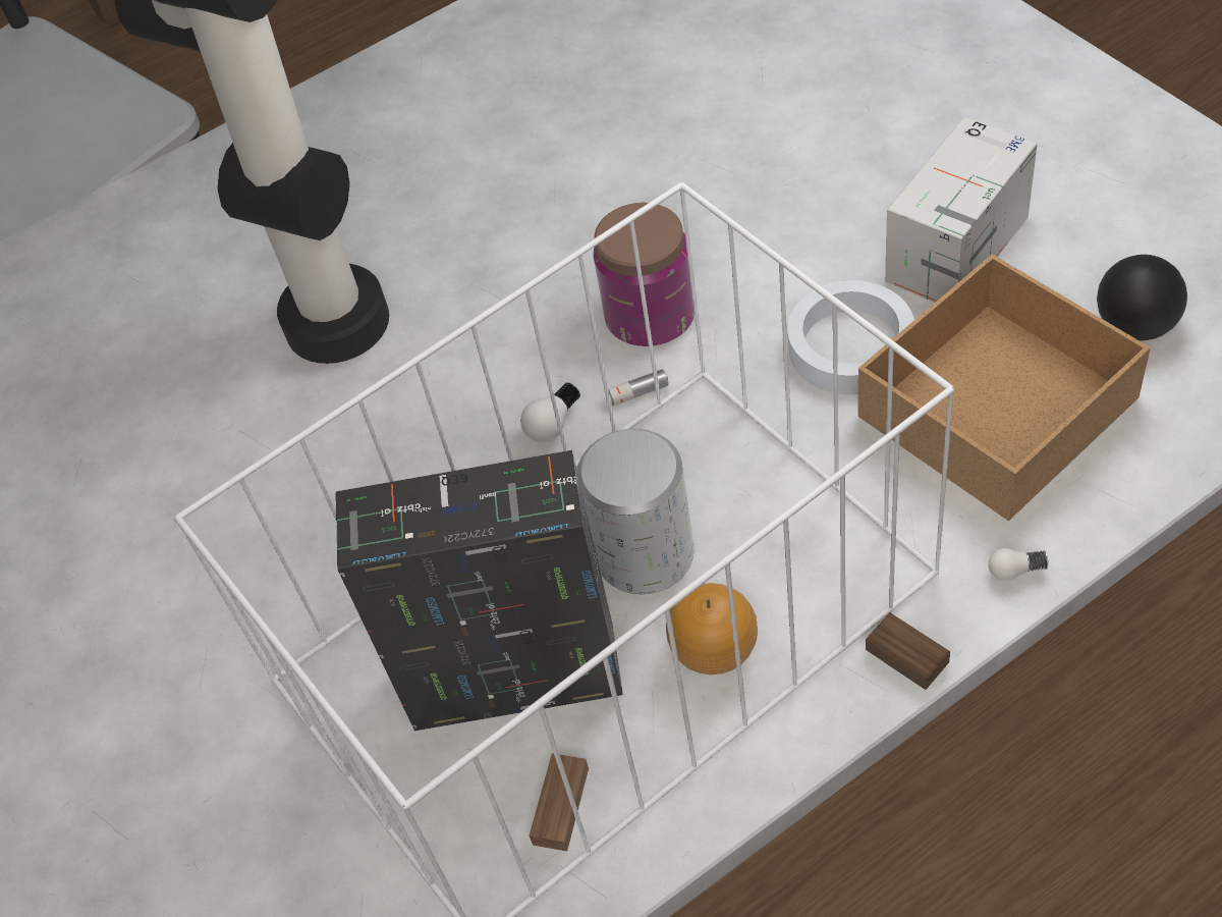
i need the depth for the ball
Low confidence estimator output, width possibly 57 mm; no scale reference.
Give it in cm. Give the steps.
Real size ≈ 6.5 cm
Edge pixels: (1106, 273), (1181, 317)
Size in the image = sqrt((1181 - 1106)^2 + (317 - 273)^2) = 87 px
Focal length ≈ 1570 px
Distance = focal length * real size / size in the image = 1570 * 6.5 / 87 = 117.3 cm
